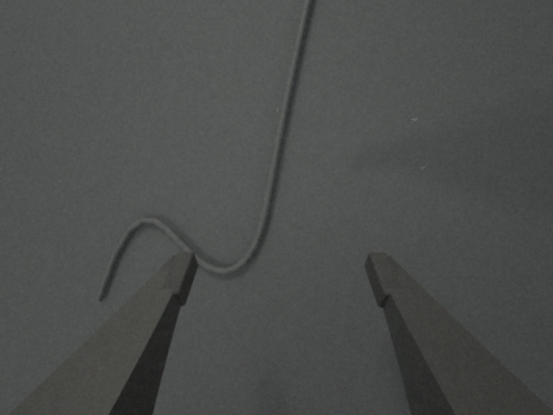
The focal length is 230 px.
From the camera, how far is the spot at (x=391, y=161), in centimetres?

Roughly 13.6 cm

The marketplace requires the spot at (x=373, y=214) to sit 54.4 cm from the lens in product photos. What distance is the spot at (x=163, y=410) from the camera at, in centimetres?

Roughly 18.9 cm

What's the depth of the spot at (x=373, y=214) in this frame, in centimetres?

Roughly 14 cm

